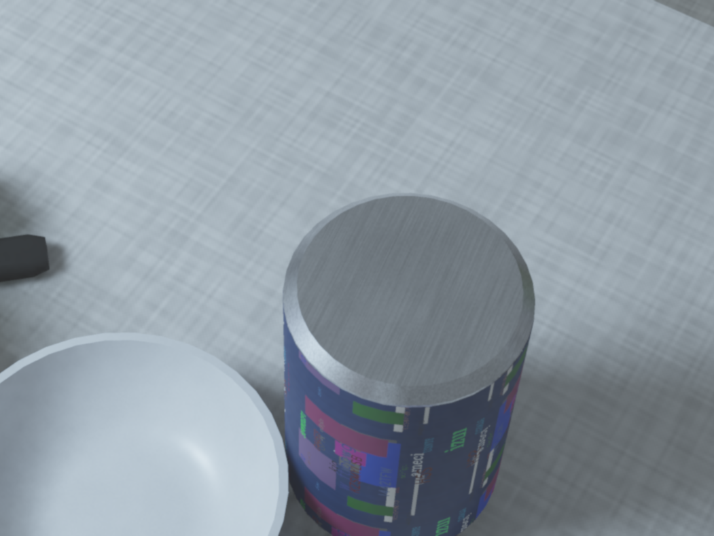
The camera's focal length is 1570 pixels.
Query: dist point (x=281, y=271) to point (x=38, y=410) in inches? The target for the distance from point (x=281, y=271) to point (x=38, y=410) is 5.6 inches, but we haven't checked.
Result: Roughly 4.2 inches.
